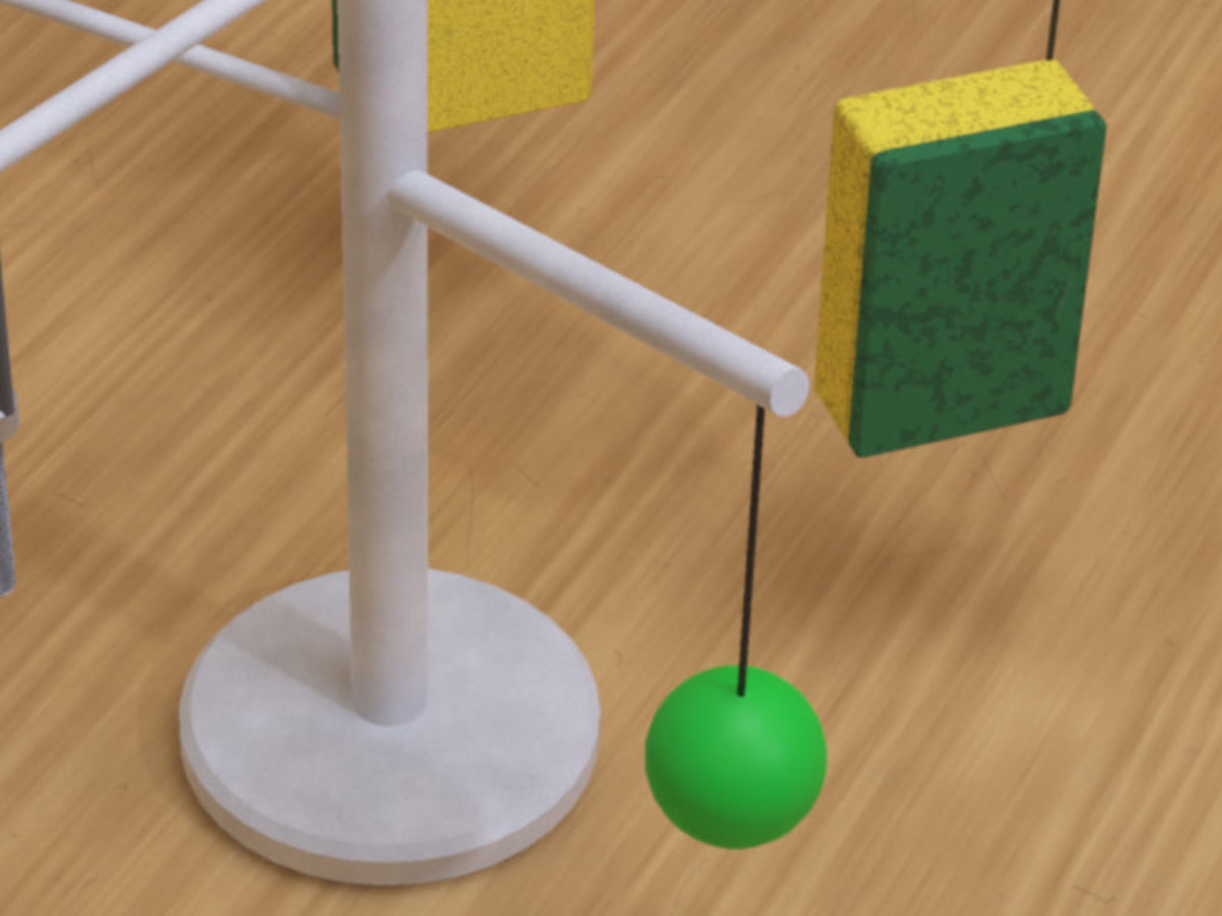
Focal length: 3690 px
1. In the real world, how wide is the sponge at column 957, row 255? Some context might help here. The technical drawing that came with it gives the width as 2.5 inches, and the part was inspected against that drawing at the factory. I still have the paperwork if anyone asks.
2.5 inches
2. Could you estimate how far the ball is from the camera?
Around 30.6 inches
